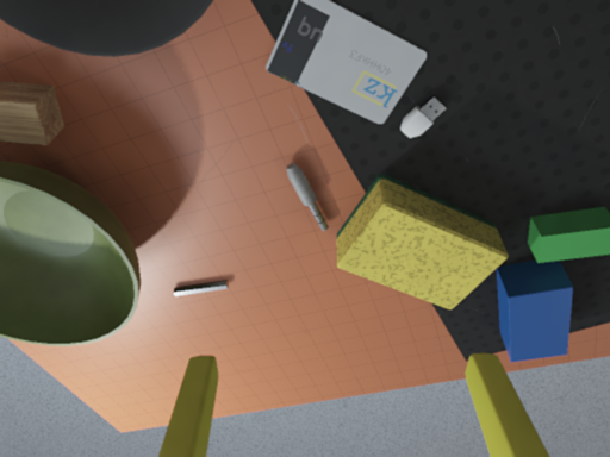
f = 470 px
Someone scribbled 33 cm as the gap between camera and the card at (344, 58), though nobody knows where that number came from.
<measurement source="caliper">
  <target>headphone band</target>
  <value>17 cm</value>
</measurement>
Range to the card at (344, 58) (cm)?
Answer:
29.2 cm.
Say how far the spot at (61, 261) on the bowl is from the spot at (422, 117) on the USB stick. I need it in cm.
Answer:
32.1 cm.
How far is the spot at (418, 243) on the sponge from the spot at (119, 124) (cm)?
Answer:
22.5 cm.
